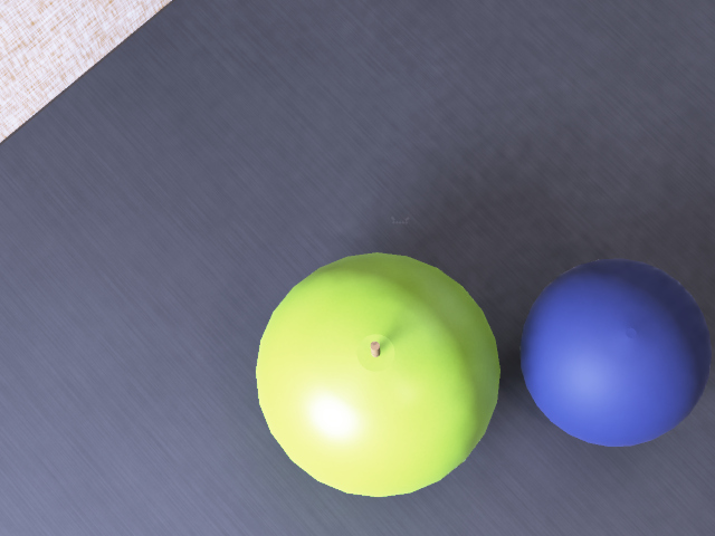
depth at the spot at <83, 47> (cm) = 117.7
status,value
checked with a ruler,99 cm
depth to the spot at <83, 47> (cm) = 99
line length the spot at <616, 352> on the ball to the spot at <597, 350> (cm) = 0.4
